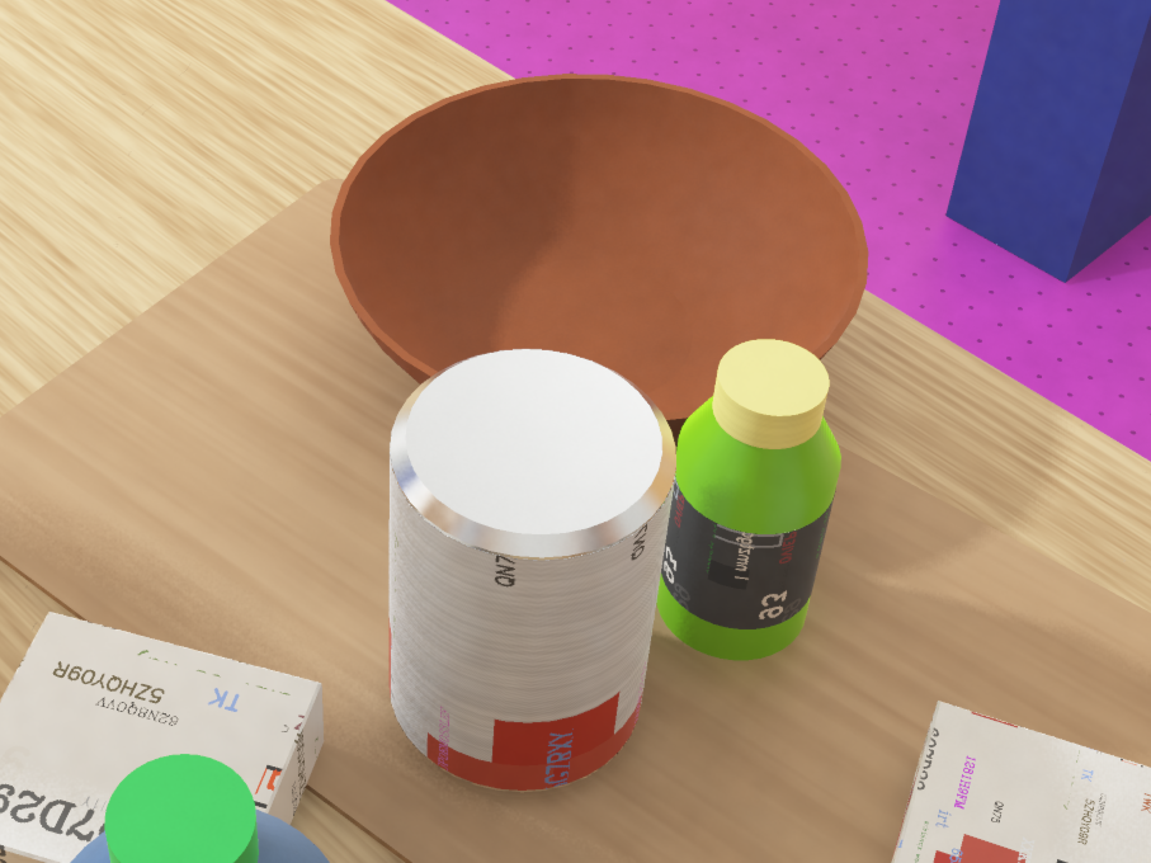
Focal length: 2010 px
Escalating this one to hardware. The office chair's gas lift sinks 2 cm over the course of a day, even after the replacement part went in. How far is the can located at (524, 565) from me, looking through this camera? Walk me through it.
Real span: about 7.1 cm
Edges: (390, 569), (660, 571)
Apparent span = sqrt((660 - 390)^2 + (571 - 569)^2) = 270 px
Depth = focal length * real span / apparent span = 2010 * 7.1 / 270 = 52.9 cm
